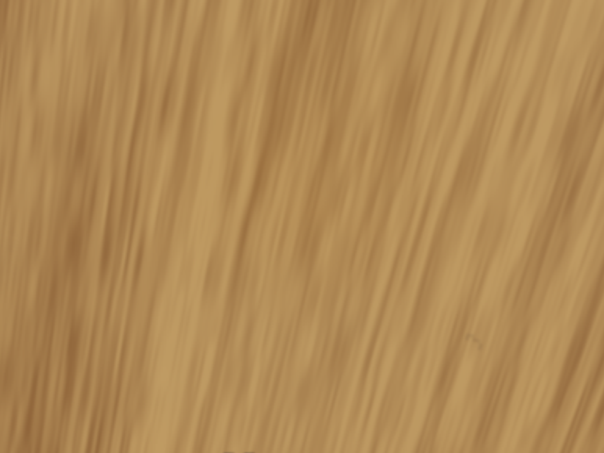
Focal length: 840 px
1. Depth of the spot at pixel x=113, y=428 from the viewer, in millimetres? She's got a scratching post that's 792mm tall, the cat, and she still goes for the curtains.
155
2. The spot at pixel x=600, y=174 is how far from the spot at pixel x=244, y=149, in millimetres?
57
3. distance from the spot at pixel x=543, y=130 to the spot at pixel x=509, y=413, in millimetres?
51
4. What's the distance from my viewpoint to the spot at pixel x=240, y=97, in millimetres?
134
